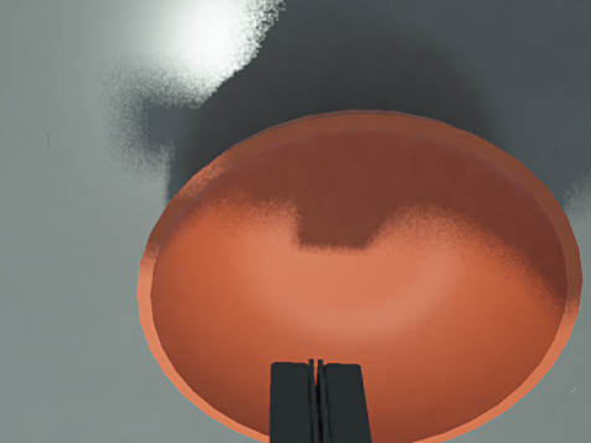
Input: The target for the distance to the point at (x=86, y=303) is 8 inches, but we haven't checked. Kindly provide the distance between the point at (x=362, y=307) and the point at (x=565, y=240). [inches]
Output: 2.4 inches
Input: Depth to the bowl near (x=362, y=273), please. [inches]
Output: 6.6 inches
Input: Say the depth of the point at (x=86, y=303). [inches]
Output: 7.1 inches
